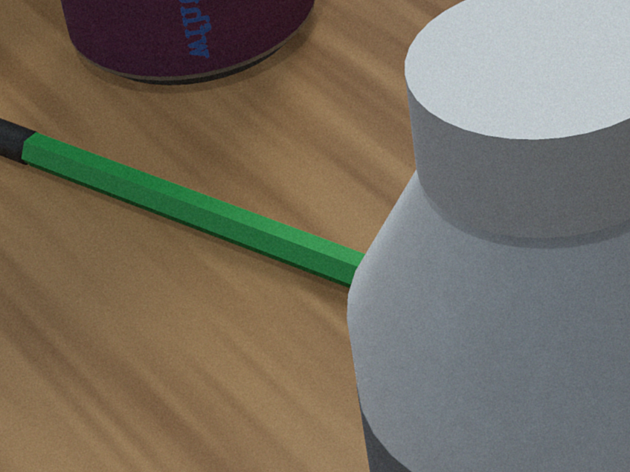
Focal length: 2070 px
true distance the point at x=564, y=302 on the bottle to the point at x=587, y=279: 3 mm.
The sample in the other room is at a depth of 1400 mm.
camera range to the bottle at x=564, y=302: 221 mm.
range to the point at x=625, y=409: 223 mm.
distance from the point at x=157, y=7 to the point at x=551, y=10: 189 mm.
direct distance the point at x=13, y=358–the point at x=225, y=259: 43 mm.
